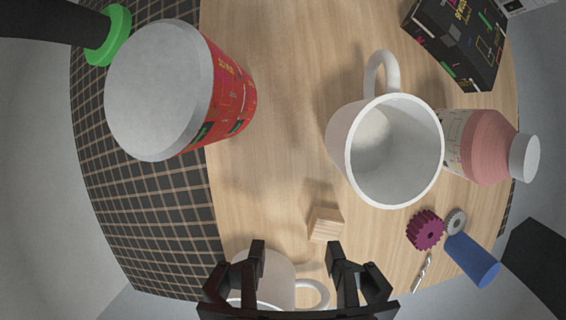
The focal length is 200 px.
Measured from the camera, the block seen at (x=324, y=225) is 17 cm away.
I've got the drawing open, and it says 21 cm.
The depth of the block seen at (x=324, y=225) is 21 cm.
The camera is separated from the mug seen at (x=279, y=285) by 20 cm.
